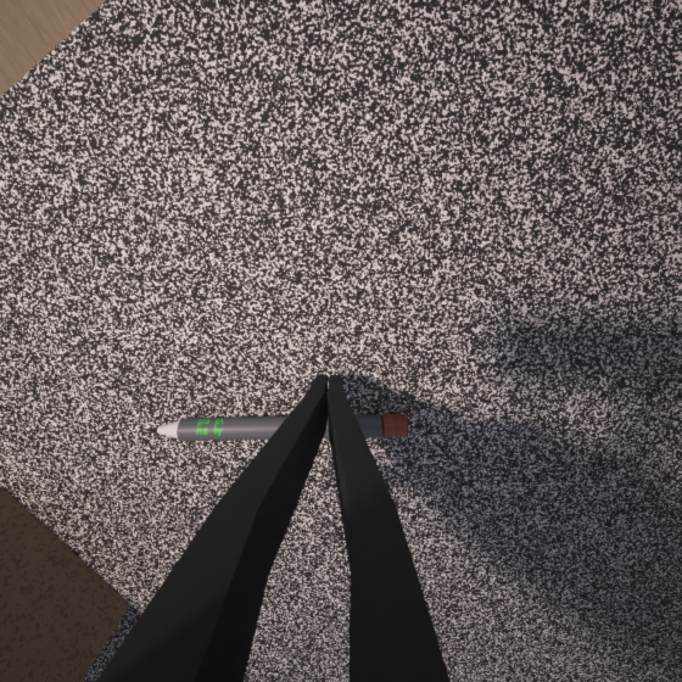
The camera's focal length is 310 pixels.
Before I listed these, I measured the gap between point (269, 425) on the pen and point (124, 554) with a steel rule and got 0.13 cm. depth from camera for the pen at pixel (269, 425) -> Maybe 0.15 m.
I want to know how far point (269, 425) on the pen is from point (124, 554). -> I think there's been a mix-up: it looks like 0.13 m, not 0.13 cm.
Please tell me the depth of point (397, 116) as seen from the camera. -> Looks like 0.124 m.
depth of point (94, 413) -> Its depth is about 0.16 m.
